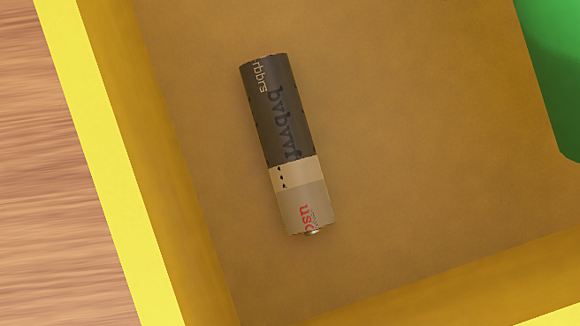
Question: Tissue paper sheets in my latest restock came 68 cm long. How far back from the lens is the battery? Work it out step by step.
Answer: Actual size ≈ 5.1 cm
Endpoints: (261, 58), (313, 233)
Size in the image = √((313 − 261)² + (233 − 58)²) = 183 px
Focal length ≈ 1420 px
Distance from the camera = focal length × actual size / size in the image = 1420 × 5.1 / 183 = 39.6 cm
